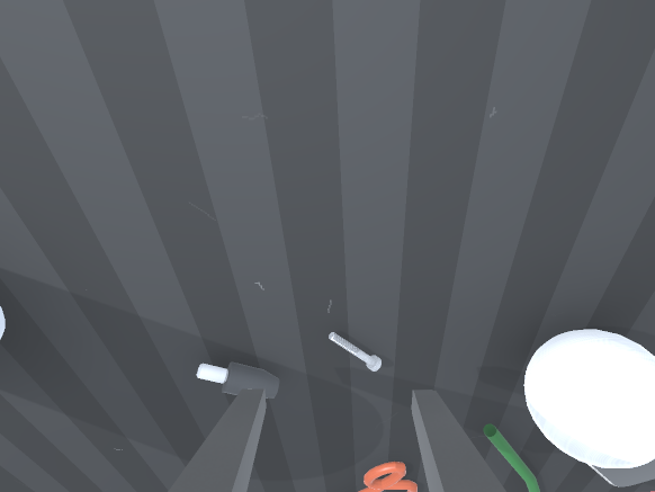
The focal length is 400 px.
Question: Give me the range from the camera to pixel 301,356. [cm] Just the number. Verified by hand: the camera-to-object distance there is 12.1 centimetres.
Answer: 12.1

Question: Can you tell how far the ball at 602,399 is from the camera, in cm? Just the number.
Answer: 9.1

